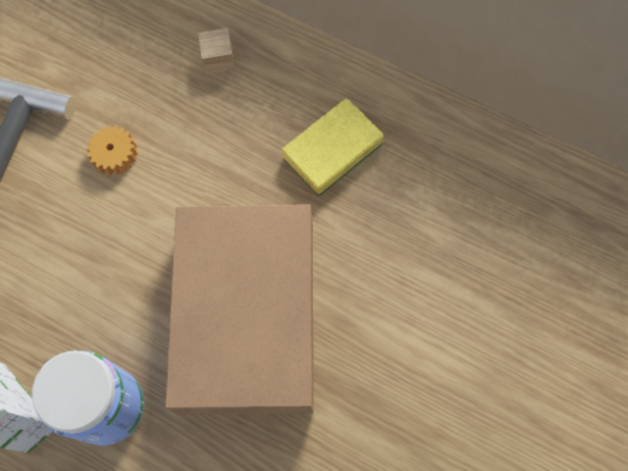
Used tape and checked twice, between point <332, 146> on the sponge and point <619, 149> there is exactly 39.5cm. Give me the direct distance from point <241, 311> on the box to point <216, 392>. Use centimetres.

~7.4cm

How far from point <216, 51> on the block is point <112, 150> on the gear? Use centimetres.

~14.7cm

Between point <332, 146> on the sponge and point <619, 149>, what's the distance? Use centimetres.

39.5cm

